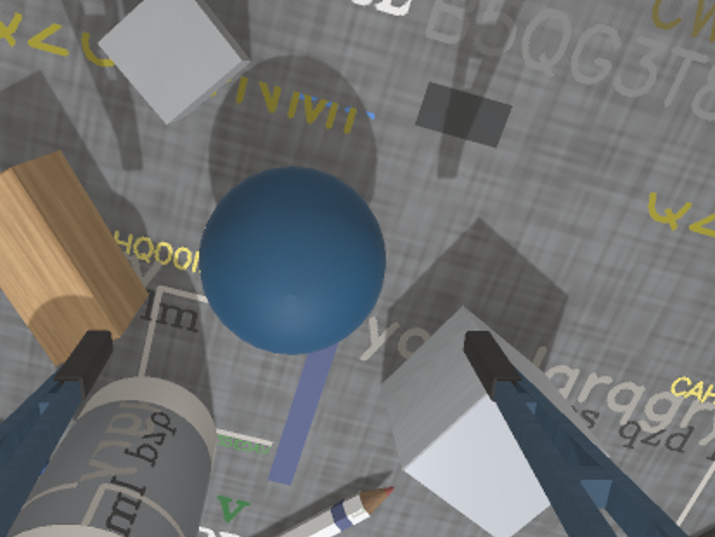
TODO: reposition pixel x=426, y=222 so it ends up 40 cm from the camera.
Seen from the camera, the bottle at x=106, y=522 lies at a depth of 14.1 cm.
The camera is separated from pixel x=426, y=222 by 18.8 cm.
